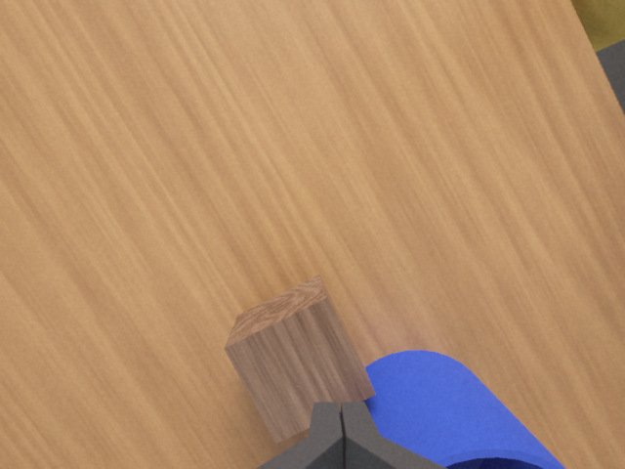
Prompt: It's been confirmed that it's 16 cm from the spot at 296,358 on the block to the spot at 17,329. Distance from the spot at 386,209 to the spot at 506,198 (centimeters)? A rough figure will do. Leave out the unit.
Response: 7

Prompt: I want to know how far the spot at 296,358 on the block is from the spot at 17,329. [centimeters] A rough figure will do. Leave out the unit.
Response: 16

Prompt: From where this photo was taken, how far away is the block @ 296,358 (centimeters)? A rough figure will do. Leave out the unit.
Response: 20

